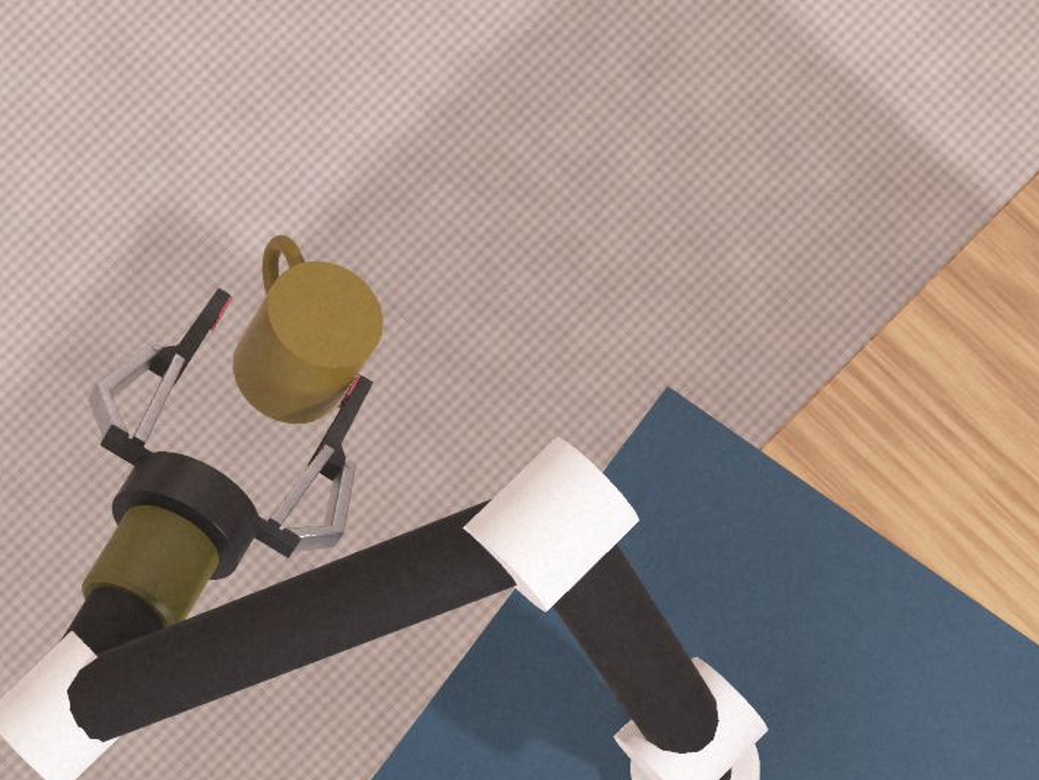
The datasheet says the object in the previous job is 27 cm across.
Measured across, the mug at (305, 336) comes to 7 cm.
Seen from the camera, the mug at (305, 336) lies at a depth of 189 cm.
